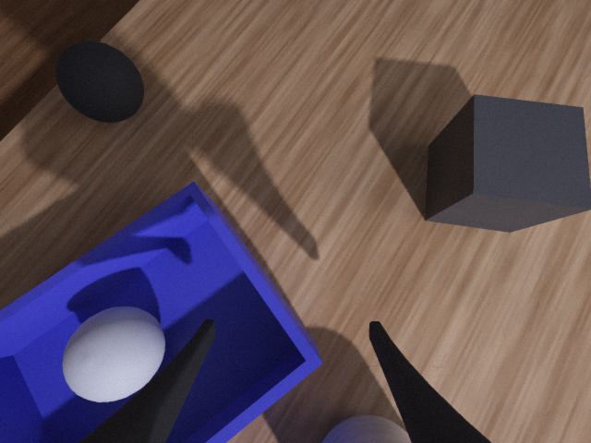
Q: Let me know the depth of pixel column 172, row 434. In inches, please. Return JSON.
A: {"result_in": 5.6}
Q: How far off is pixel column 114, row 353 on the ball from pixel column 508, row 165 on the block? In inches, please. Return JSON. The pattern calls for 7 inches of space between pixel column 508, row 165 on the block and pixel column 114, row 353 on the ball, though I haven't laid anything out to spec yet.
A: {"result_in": 7.2}
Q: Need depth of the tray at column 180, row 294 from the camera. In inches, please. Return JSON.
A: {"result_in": 6.3}
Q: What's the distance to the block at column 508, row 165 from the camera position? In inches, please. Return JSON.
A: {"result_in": 4.9}
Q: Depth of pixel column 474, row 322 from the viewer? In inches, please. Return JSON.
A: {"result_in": 6.2}
